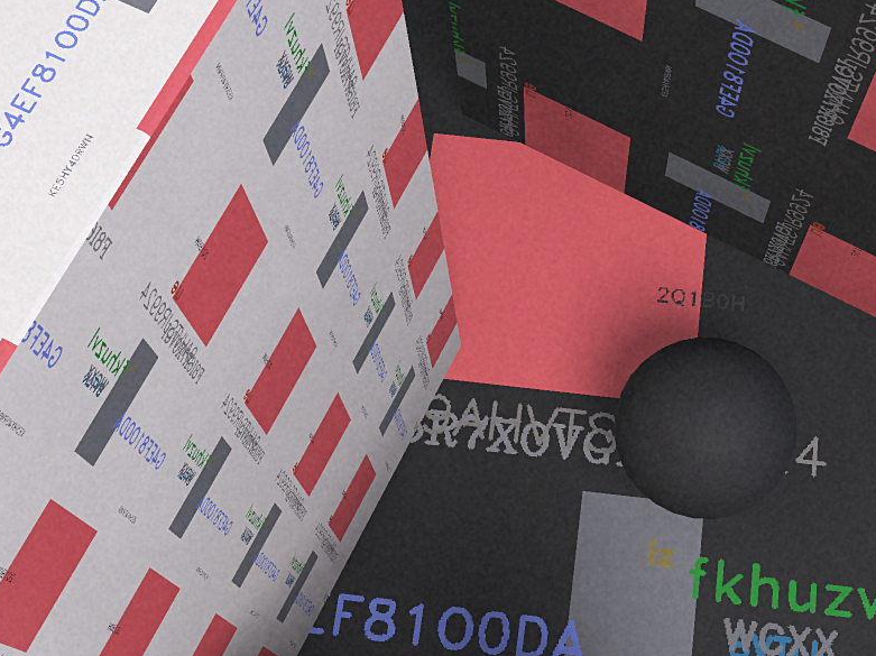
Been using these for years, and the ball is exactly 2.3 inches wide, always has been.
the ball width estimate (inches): 2.3
